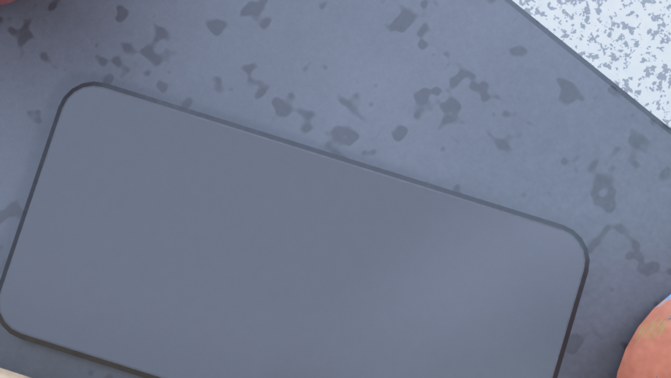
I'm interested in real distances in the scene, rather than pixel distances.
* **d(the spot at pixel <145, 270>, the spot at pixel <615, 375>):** 0.134 metres
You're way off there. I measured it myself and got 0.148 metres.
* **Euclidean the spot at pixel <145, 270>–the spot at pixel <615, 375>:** 0.148 metres
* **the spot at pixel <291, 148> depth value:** 0.482 metres
